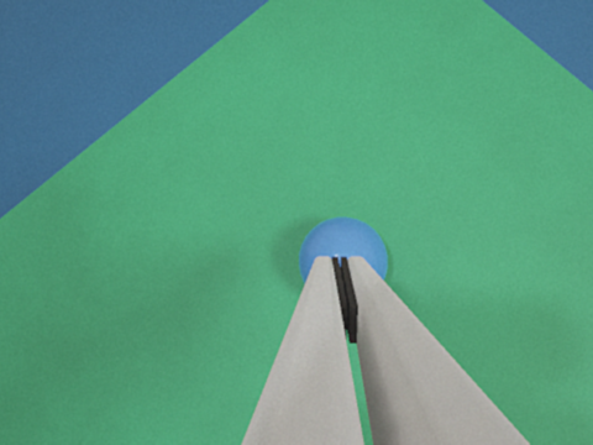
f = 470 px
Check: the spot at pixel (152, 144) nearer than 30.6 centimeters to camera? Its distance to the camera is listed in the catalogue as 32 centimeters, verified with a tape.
nope
